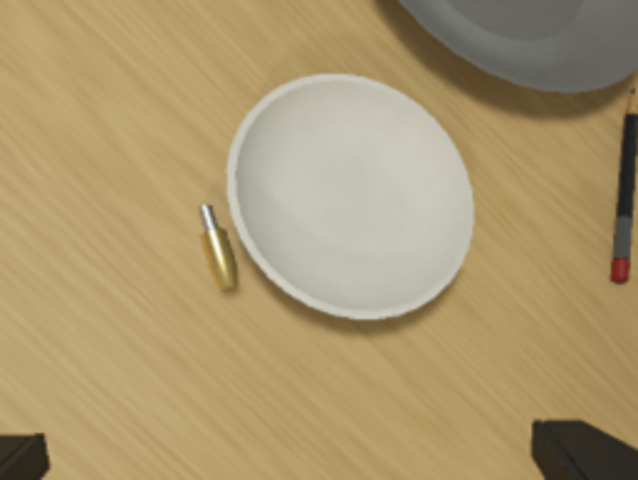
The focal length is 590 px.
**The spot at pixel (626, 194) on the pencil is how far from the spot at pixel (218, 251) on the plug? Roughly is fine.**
About 0.2 meters apart.

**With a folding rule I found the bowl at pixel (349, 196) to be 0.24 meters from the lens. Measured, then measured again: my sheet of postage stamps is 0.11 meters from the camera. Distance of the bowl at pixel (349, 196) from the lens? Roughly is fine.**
No need to estimate: it's 0.24 meters.

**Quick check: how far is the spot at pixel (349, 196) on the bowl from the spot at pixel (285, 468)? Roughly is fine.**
It comes to 0.11 meters.

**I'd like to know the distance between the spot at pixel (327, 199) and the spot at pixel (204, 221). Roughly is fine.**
Straight line: 0.05 meters.

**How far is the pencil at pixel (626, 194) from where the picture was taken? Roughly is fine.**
That's 0.28 meters.

